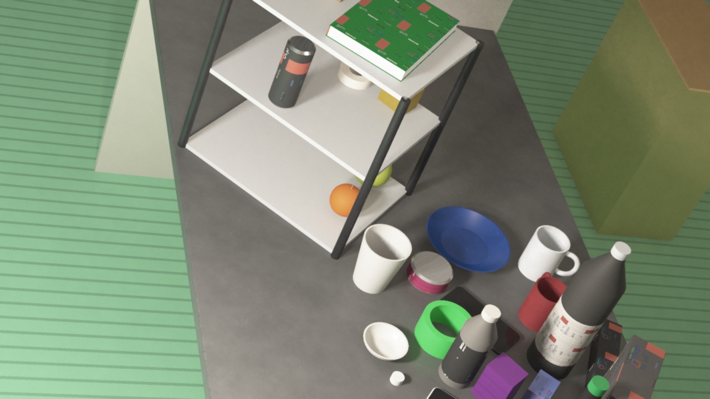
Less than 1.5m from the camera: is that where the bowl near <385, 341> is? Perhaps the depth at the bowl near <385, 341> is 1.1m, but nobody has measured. no
